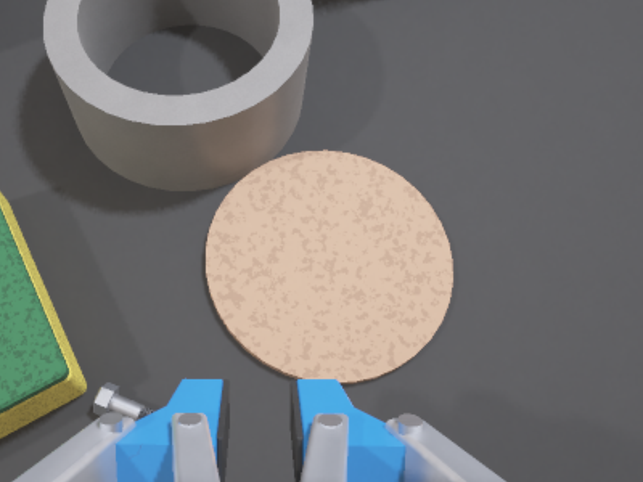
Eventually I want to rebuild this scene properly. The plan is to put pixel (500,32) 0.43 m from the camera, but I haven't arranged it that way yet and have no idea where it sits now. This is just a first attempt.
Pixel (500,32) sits 0.3 m from the camera.
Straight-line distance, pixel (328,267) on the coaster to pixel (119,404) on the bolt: 0.09 m.
